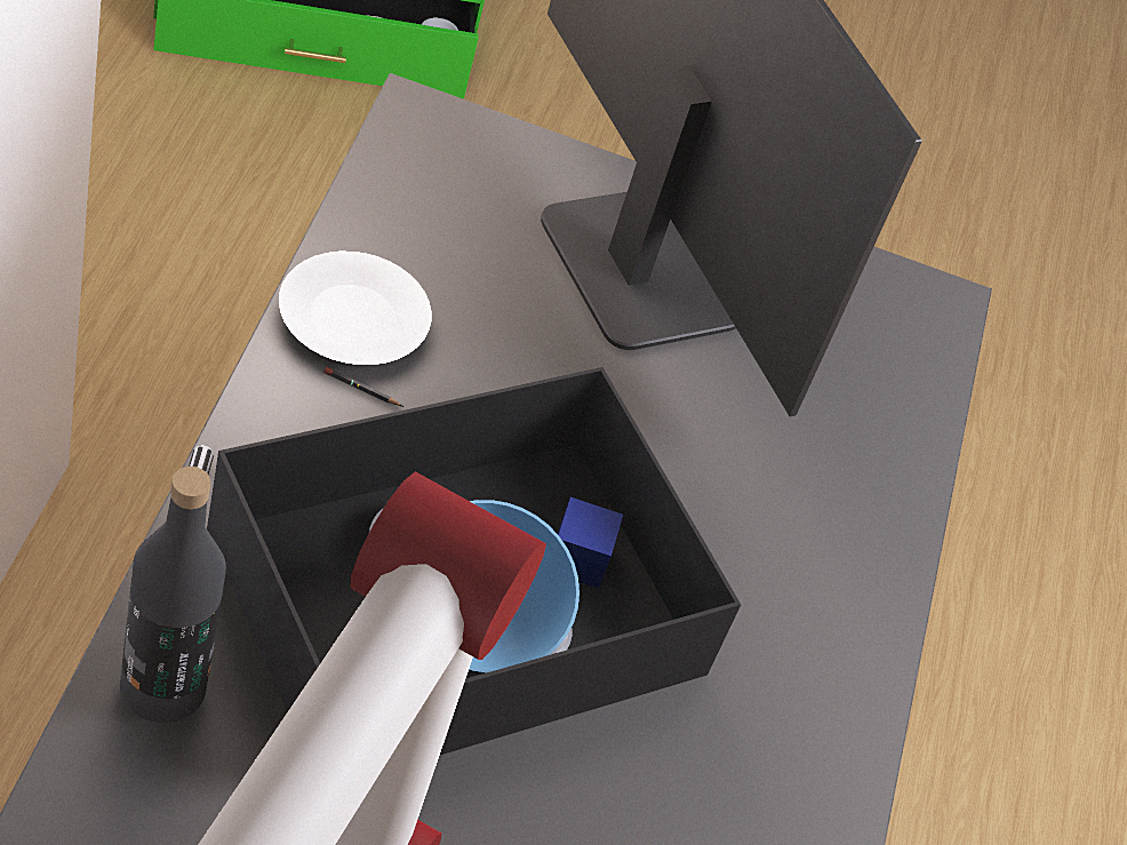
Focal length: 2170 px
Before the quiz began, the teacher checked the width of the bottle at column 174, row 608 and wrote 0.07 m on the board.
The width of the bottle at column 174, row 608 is 0.07 m.
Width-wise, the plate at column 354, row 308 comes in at 0.15 m.
